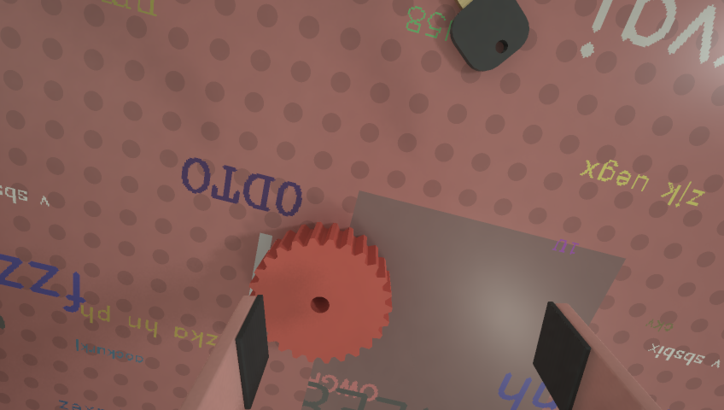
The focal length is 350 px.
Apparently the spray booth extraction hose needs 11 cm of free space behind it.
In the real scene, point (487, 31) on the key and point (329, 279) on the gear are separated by 10 cm, point to point.
